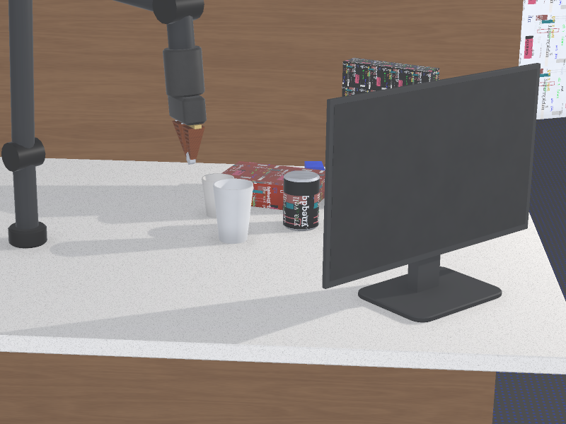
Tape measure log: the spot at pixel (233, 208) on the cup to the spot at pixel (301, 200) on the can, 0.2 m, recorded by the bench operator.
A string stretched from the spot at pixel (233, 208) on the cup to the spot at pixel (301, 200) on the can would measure 0.2 m.
